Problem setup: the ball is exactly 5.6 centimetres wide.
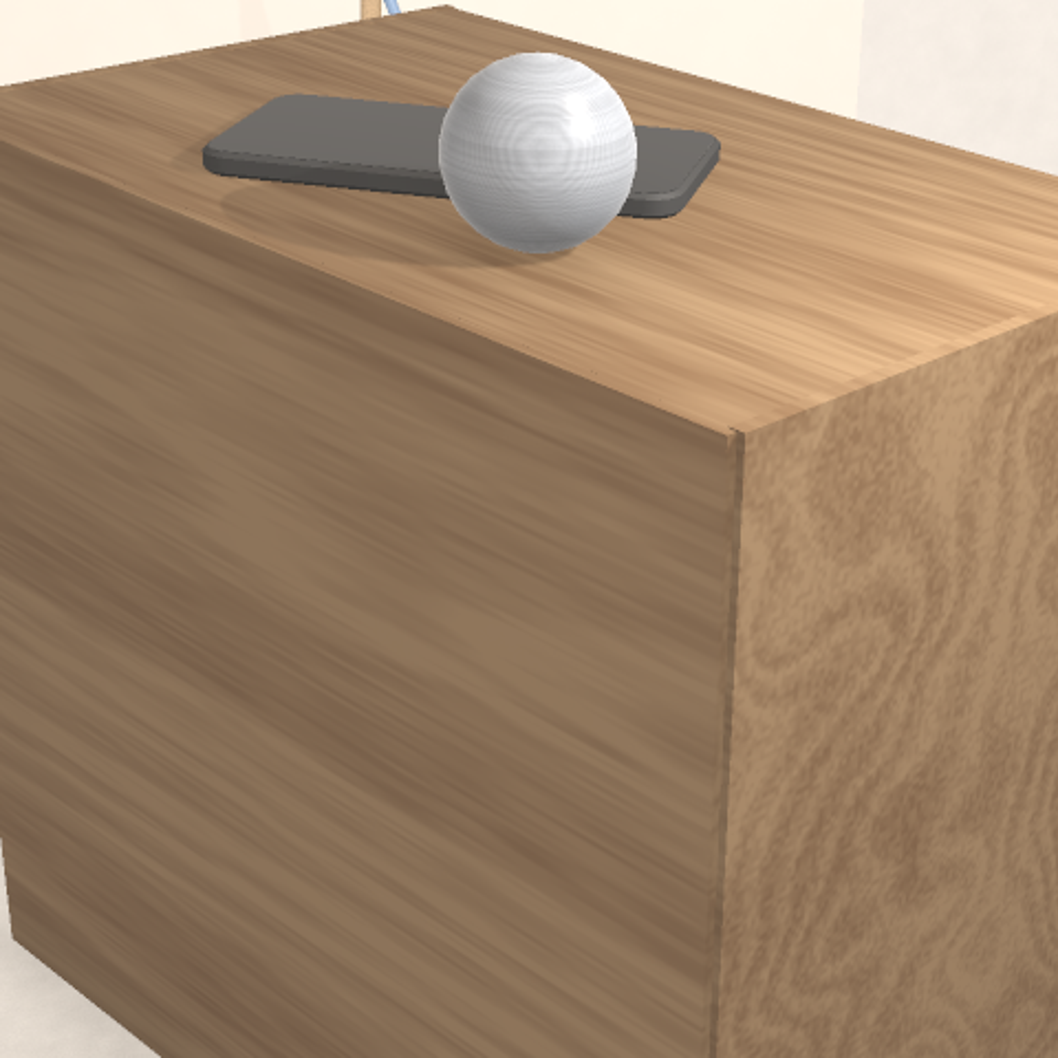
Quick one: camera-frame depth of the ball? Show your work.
Real size = 5.6 cm (as stated)
Edge pixels: (439, 153), (635, 153)
Apparent size = 635 − 439 = 196 px
Focal length ≈ 2290 px
Distance = focal length × real size ÷ apparent size = 2290 × 5.6 ÷ 196 = 65.4 cm
